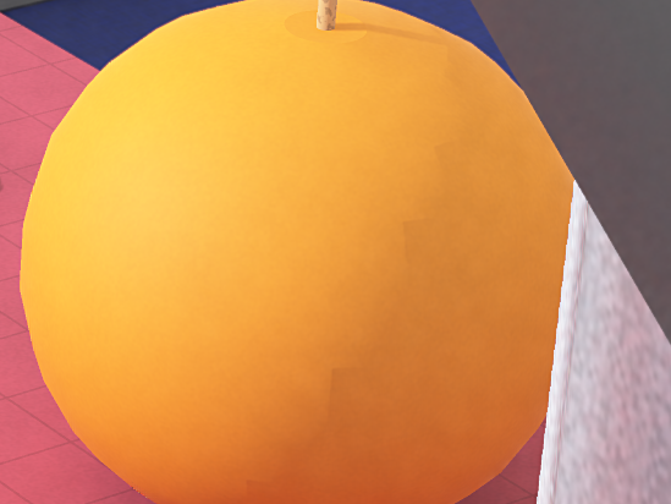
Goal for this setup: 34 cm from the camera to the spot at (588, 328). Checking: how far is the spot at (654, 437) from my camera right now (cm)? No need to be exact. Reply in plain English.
About 36 cm.
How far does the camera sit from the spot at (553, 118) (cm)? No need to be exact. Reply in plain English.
Roughly 35 cm from the viewpoint.
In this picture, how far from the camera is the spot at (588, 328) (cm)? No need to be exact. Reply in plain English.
Approximately 37 cm.
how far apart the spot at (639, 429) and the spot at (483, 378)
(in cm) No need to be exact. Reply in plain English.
Roughly 23 cm.
